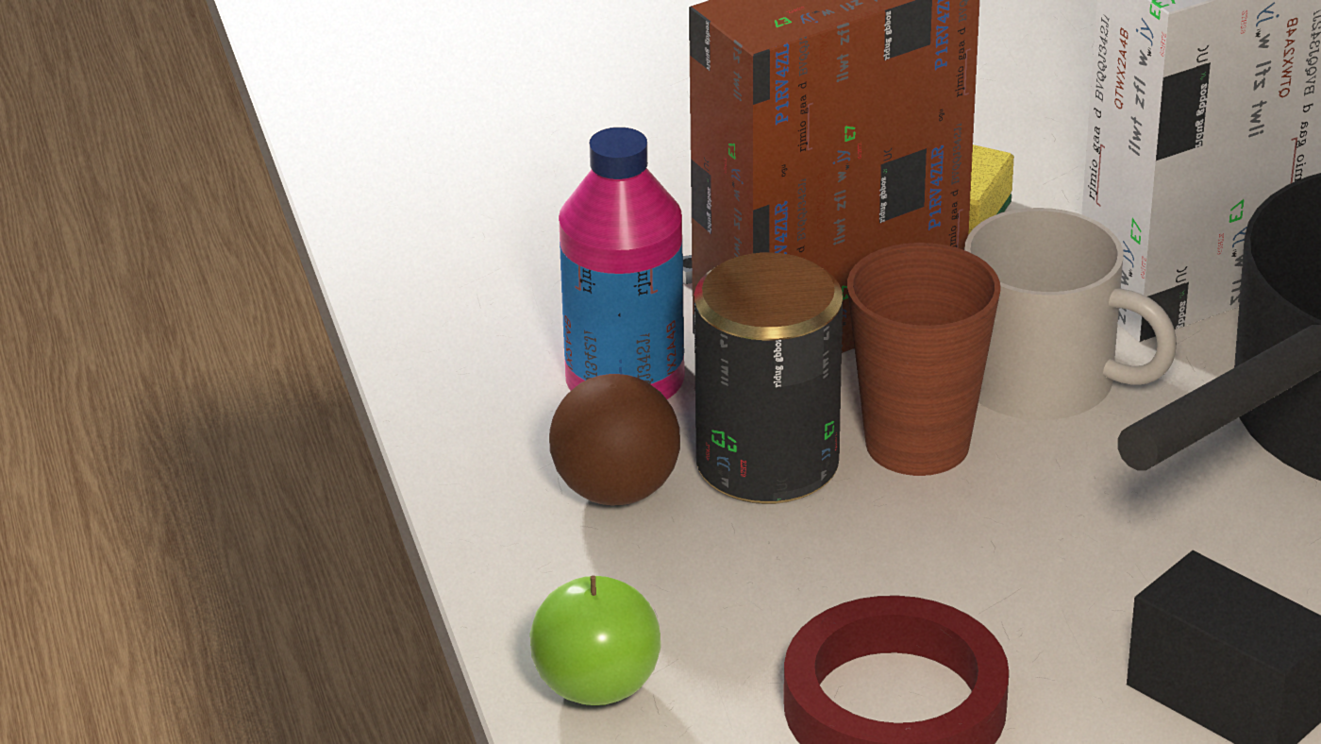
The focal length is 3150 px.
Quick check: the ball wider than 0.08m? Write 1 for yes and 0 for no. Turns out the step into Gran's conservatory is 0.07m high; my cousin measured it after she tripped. 0
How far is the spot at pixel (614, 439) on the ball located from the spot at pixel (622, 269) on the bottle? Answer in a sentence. The distance from the spot at pixel (614, 439) on the ball to the spot at pixel (622, 269) on the bottle is 0.1m.
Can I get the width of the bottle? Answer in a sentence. The true width of the bottle is 0.06m.
